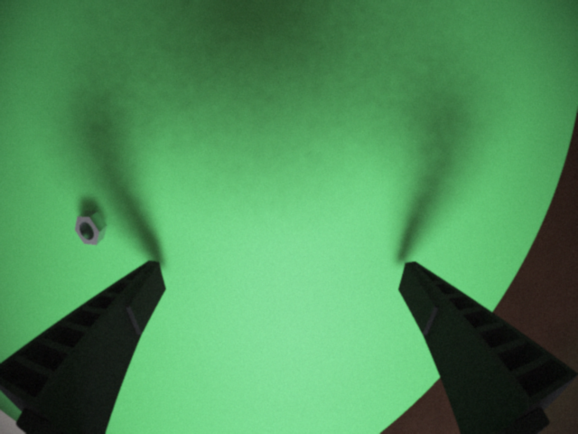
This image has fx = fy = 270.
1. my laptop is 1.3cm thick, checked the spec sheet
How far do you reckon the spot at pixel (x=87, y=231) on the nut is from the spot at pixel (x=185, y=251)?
4.8cm.
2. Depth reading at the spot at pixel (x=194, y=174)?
9cm.
